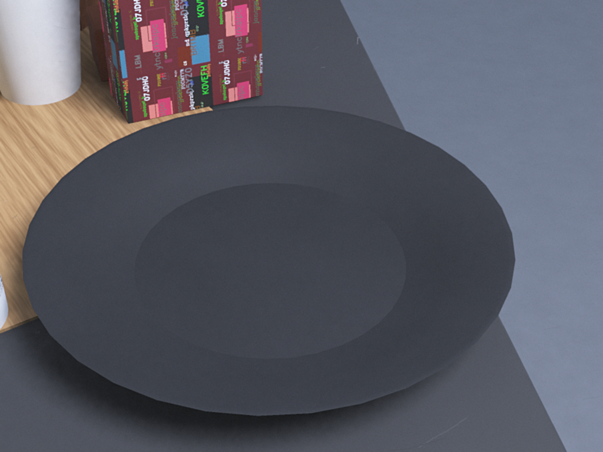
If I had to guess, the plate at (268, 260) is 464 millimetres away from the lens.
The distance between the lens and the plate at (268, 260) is 480 millimetres.
